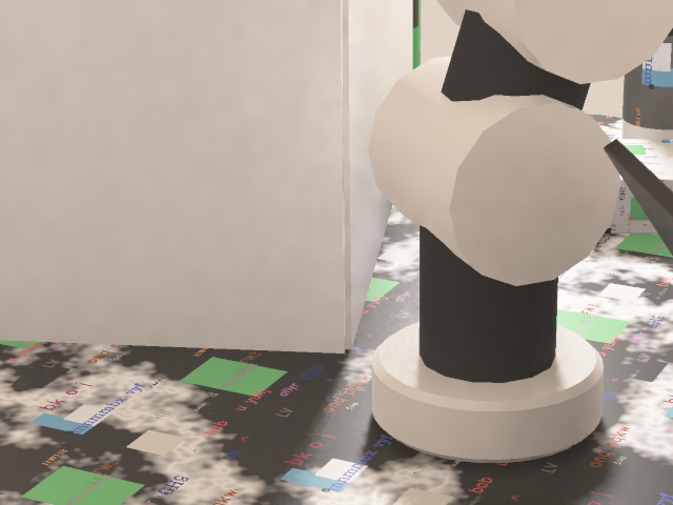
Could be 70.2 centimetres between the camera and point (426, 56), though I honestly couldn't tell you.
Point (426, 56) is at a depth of 531.7 centimetres.
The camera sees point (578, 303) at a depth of 117.4 centimetres.
